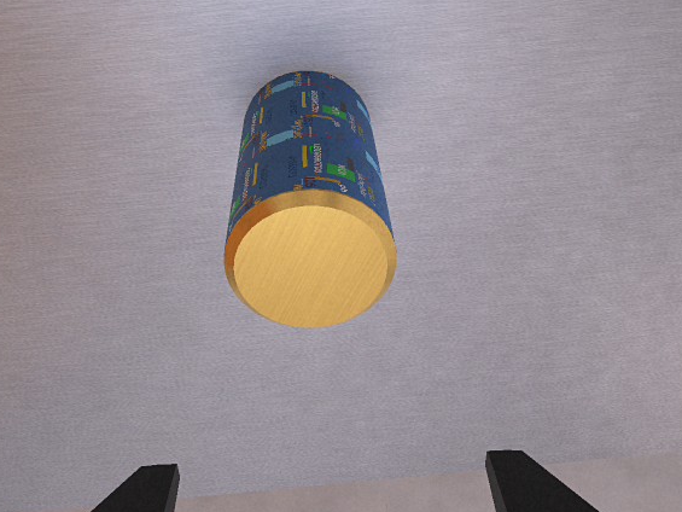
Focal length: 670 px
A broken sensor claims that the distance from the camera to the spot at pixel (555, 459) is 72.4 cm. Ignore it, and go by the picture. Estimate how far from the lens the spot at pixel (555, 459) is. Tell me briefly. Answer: 53.4 cm from the camera.
